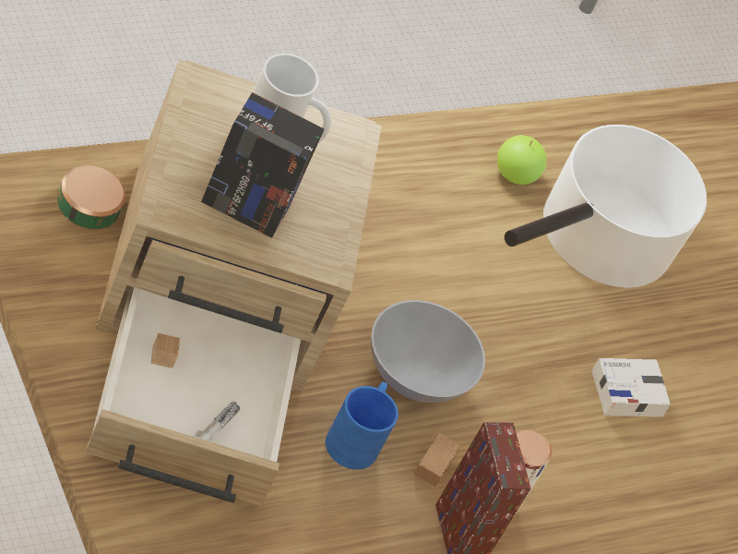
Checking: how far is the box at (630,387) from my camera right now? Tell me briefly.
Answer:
Depth: 3.6 meters.
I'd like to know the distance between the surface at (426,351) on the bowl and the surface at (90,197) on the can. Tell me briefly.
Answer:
They're about 0.48 meters apart.
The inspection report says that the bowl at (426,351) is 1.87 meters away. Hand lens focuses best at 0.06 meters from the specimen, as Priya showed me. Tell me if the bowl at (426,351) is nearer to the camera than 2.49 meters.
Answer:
yes
